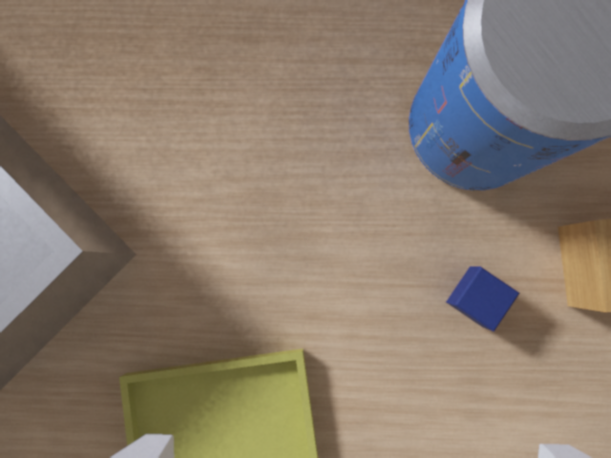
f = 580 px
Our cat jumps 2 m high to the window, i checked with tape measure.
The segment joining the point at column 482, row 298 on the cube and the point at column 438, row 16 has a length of 0.143 m.
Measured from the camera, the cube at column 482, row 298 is 0.263 m away.
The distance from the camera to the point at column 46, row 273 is 0.226 m.
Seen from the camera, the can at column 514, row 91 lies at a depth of 0.168 m.
